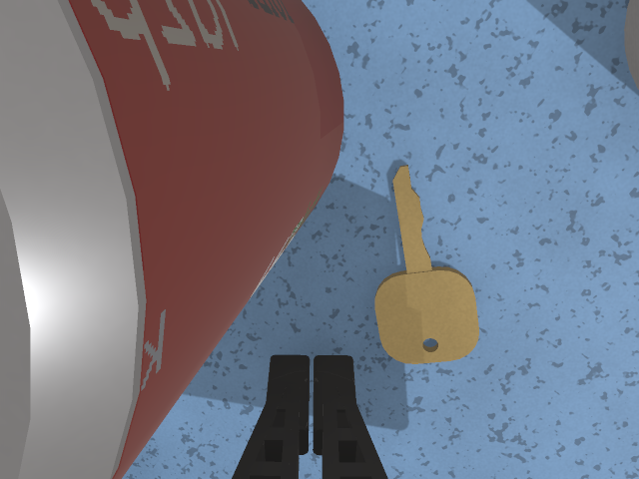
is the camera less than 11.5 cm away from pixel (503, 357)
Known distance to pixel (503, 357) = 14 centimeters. no
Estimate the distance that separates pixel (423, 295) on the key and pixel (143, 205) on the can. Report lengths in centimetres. around 11.1 cm
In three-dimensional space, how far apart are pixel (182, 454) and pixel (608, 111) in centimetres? around 14.7 cm
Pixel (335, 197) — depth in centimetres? around 13.5 cm
